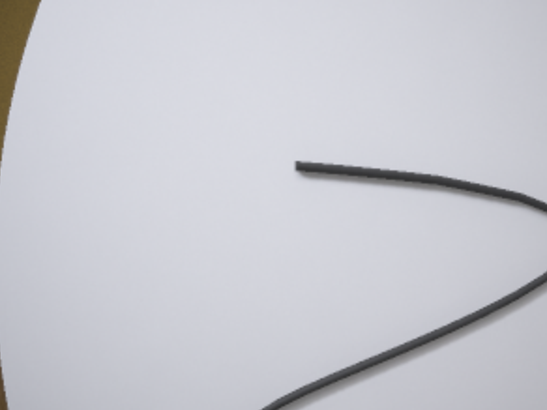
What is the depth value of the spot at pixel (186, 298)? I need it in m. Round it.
0.2 metres.
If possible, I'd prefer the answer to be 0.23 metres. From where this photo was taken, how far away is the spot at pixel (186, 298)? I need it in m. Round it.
0.2 metres.
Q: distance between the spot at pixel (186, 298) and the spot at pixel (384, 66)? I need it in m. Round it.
0.15 metres.
